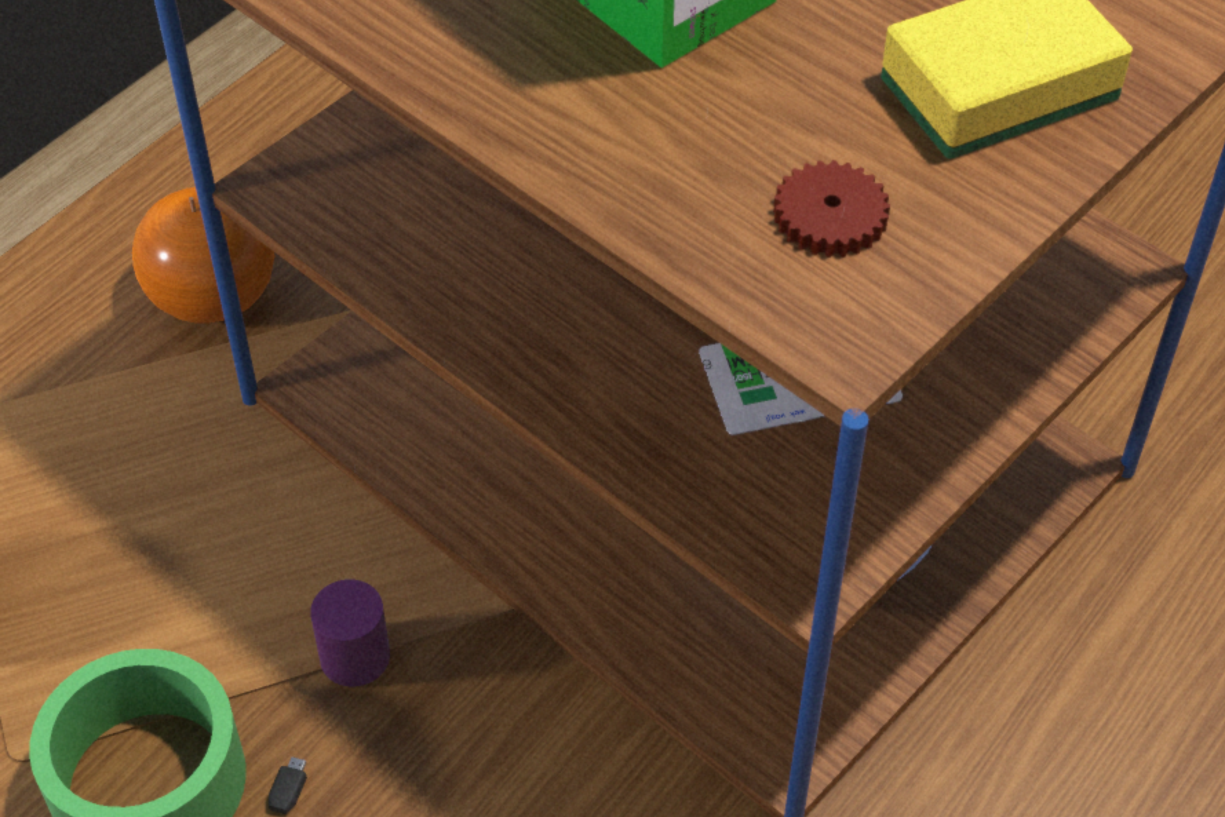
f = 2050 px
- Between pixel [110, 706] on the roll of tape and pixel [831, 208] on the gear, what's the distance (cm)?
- around 46.6 centimetres
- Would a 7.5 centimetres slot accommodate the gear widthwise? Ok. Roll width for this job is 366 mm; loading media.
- yep
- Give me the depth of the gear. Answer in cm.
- around 80.7 centimetres
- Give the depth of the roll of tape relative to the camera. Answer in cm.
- around 101.7 centimetres
